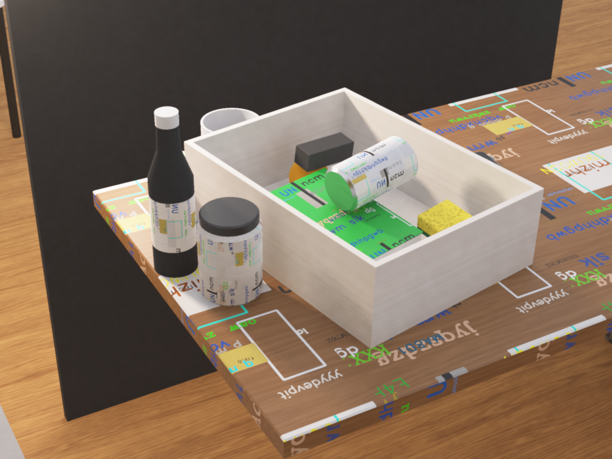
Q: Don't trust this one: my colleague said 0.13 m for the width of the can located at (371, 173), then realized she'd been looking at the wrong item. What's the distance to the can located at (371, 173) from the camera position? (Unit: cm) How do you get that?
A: Real size ≈ 6.5 cm
Endpoints: (360, 152), (382, 194)
Size in the image = √((382 − 360)² + (194 − 152)²) = 47 px
Focal length ≈ 1050 px
Depth = focal length × real size ÷ size in the image = 1050 × 6.5 ÷ 47 = 145.2 cm
